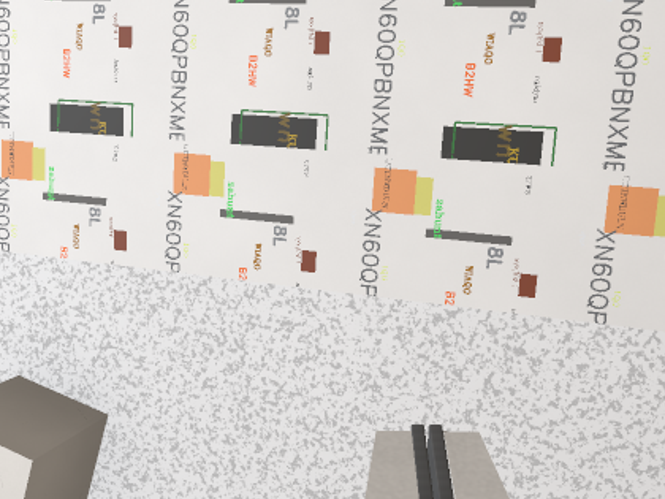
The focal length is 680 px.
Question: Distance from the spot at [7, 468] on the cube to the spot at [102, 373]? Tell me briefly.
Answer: Approximately 5.5 cm.

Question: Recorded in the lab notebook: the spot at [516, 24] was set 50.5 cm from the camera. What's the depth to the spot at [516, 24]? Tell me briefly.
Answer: 50.5 cm from the camera.

